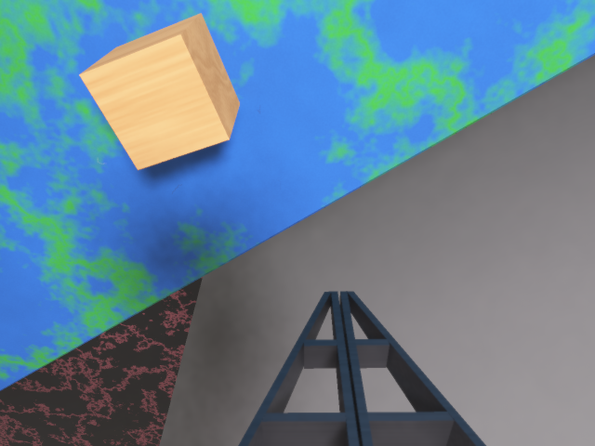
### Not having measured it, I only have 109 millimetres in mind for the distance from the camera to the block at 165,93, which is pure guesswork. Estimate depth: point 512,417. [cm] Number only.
39.1

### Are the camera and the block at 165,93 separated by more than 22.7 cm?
no

